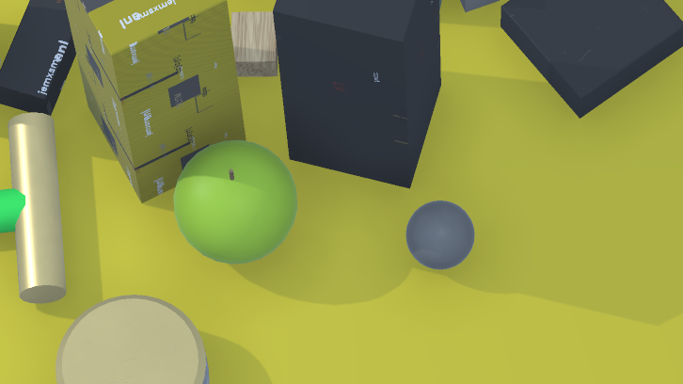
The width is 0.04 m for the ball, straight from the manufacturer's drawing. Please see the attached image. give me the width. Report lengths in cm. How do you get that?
Physical size ≈ 4.0 cm (your figure)
There's nothing to calculate: the width is 4.0 cm.
